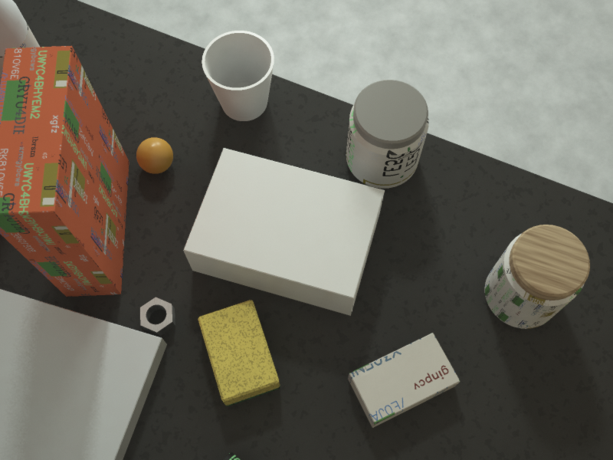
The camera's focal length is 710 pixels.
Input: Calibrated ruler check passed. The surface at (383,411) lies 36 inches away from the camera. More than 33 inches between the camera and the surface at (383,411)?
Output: Yes
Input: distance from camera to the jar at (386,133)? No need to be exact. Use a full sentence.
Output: The camera is separated from the jar at (386,133) by 38 inches.
